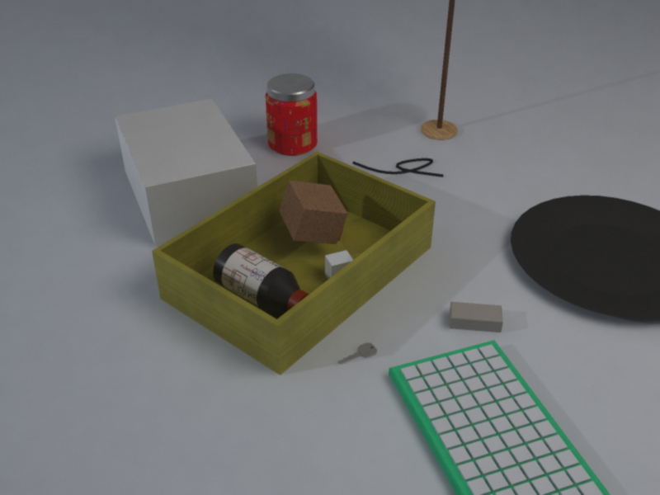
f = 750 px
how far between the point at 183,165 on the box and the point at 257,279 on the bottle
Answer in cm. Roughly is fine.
22 centimeters
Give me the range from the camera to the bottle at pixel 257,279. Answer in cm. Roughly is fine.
88 centimeters
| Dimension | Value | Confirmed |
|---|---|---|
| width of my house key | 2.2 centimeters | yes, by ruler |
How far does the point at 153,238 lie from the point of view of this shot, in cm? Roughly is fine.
102 centimeters
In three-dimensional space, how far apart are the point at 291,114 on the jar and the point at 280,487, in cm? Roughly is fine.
62 centimeters
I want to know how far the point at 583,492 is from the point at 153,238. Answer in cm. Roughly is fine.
62 centimeters
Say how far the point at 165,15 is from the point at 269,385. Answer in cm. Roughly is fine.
115 centimeters
